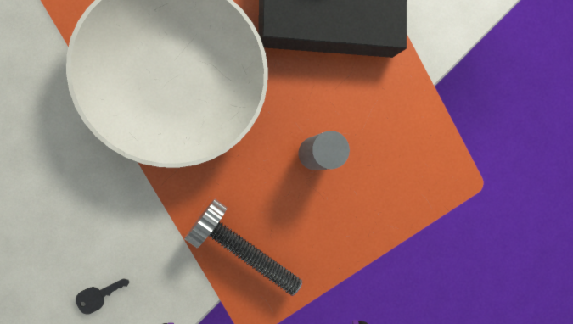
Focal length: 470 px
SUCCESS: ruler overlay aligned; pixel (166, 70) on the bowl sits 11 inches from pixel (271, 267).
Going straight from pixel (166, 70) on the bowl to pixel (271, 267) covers 11 inches.
